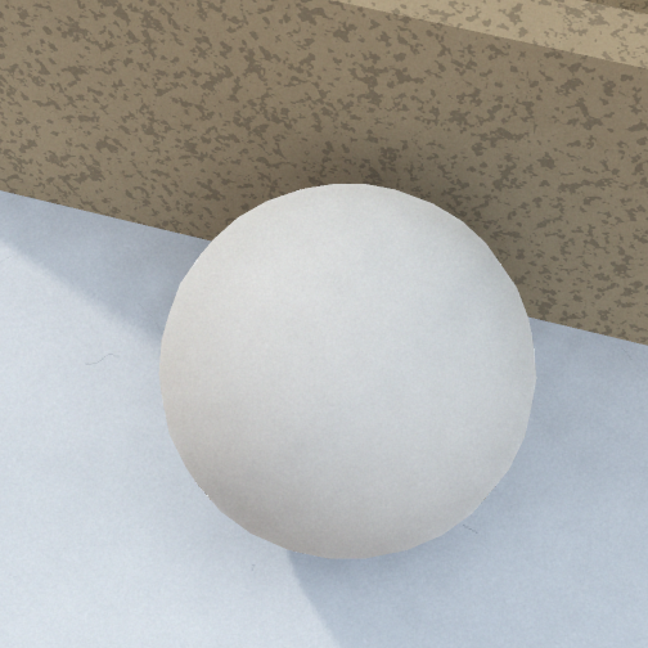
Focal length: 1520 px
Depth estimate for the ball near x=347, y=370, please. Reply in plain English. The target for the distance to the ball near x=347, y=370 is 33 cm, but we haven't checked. It's about 23.8 cm away.
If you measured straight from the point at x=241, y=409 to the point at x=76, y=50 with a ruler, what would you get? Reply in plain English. It's about 9.2 cm.
